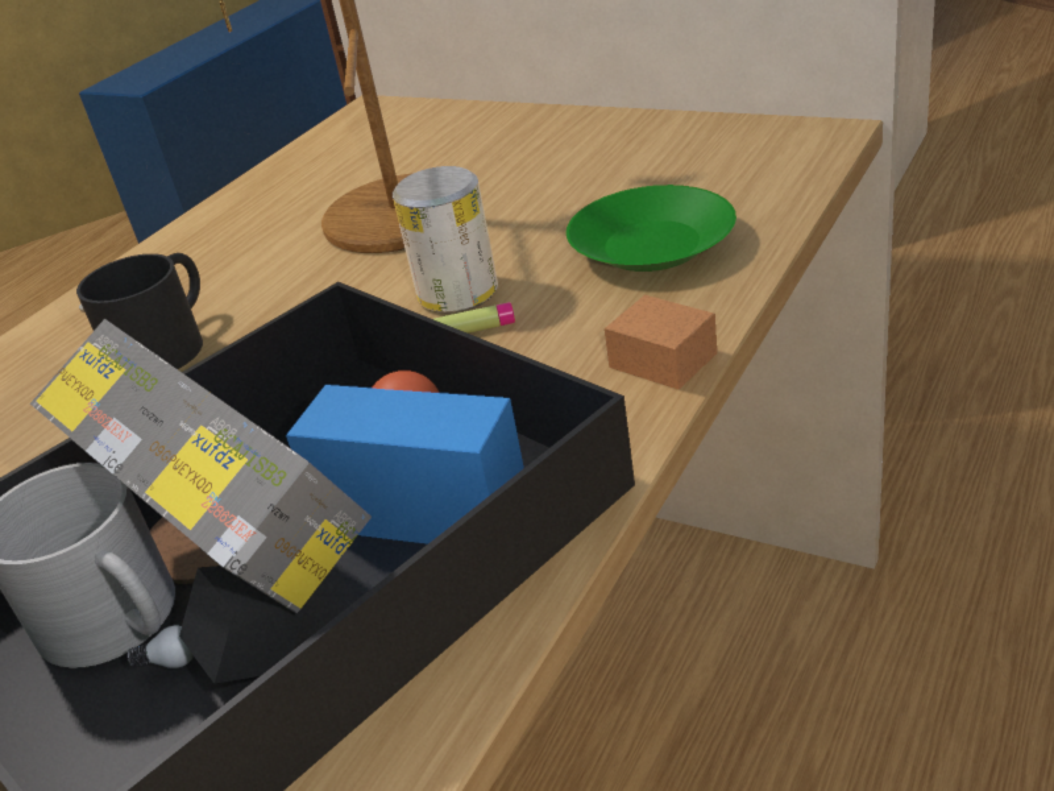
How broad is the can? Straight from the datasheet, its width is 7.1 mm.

I think there's been a mix-up: it looks like 7.1 cm, not 7.1 mm.

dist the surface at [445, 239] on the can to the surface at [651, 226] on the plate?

approx. 22 cm

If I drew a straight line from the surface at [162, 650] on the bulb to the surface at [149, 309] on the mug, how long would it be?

approx. 36.8 cm

